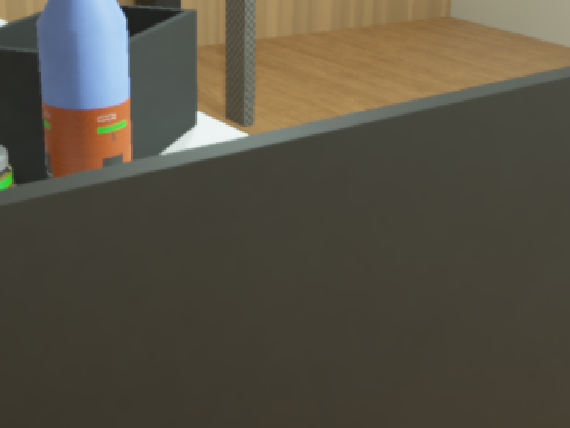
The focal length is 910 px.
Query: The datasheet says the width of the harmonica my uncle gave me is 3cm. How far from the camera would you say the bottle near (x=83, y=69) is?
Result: 85cm.
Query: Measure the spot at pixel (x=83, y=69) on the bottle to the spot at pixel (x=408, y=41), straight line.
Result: 413cm.
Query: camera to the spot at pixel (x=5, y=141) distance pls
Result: 107cm.
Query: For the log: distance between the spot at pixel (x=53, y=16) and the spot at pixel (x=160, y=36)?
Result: 31cm.
